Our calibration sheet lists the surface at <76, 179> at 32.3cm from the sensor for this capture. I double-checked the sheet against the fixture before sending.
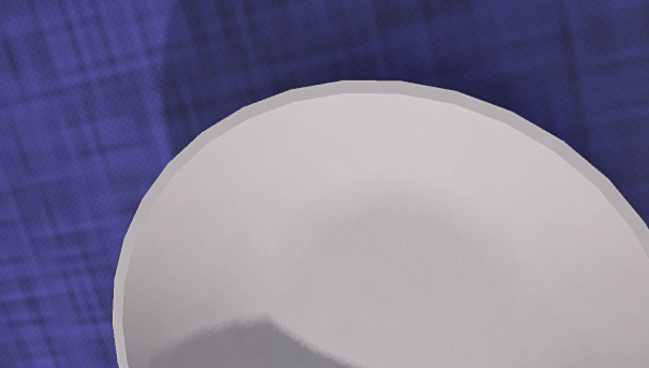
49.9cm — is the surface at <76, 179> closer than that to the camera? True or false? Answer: true
